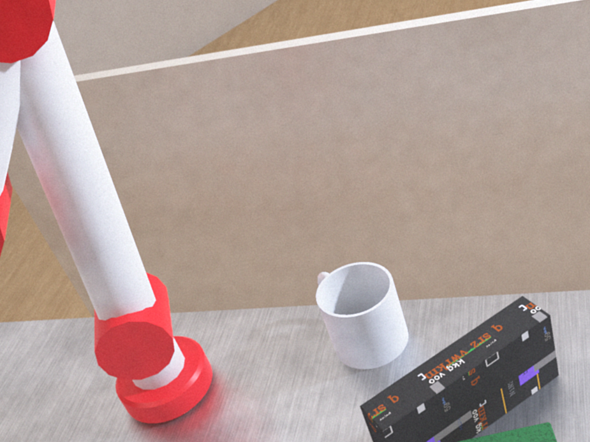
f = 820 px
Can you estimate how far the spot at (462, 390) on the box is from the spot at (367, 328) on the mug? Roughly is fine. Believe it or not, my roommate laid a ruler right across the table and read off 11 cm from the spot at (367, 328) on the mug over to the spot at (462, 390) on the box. 11 cm
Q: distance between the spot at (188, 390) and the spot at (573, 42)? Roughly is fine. 46 cm
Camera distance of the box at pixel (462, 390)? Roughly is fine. 58 cm
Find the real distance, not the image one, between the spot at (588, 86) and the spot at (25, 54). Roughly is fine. 50 cm
